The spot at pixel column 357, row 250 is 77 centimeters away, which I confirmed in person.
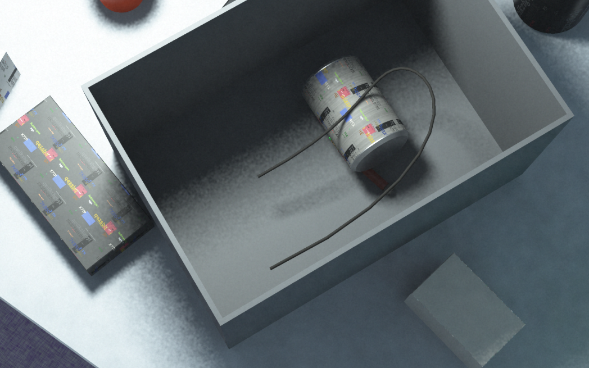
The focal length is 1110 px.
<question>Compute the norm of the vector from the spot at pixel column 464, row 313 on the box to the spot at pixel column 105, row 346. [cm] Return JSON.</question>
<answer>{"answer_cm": 28}</answer>
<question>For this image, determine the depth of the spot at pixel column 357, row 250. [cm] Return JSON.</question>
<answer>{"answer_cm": 77}</answer>
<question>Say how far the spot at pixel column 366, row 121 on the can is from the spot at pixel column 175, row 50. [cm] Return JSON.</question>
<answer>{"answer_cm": 17}</answer>
